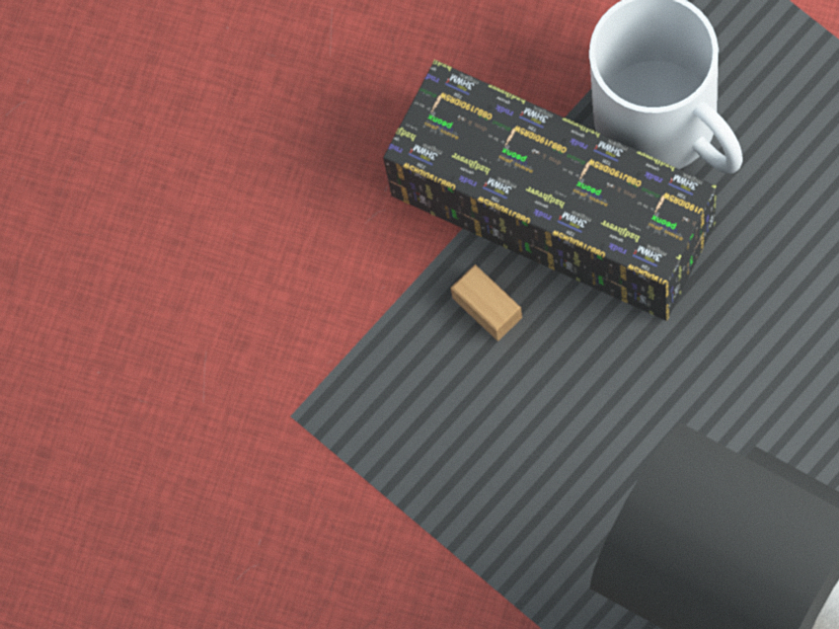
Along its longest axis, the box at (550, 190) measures 0.2 m.
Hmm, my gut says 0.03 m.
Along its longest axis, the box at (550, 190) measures 0.2 m.
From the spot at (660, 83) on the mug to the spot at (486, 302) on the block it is 0.19 m.
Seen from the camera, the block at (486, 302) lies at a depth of 2.45 m.
